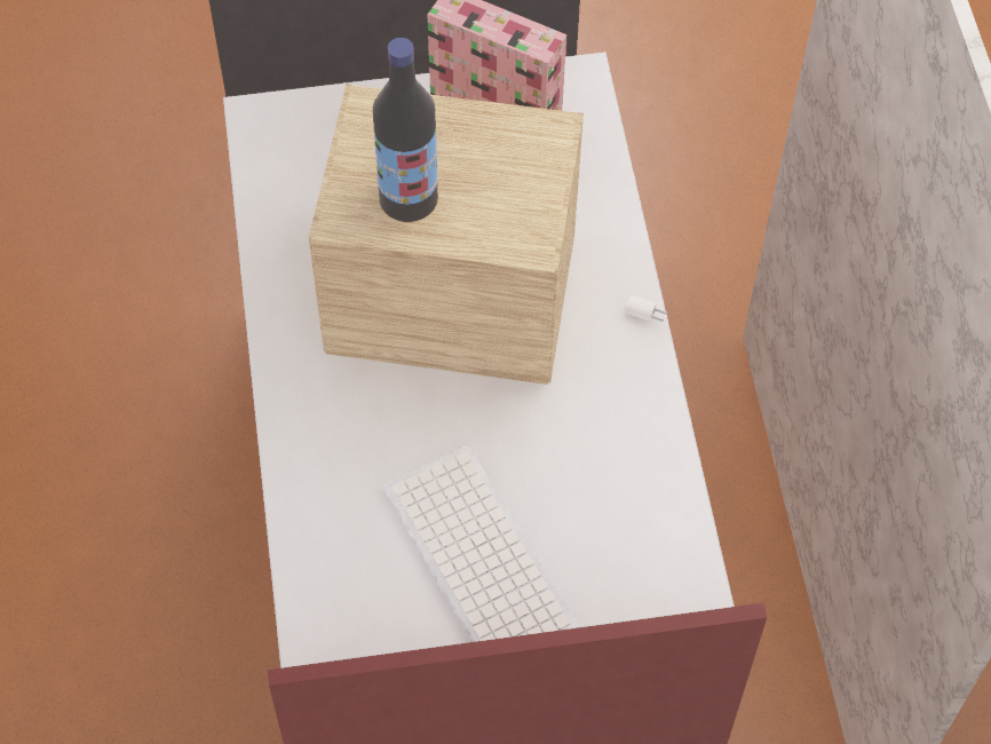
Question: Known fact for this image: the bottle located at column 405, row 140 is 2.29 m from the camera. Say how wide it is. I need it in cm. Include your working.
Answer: Distance from the camera ≈ 229.0 cm (your figure)
Opposite edges: (375, 132), (435, 127)
Apparent size = √((435 − 375)² + (132 − 127)²) = 60 px
Focal length ≈ 1970 px
Real size = distance from the camera × apparent size / focal length = 229.0 × 60 / 1970 = 7.0 cm
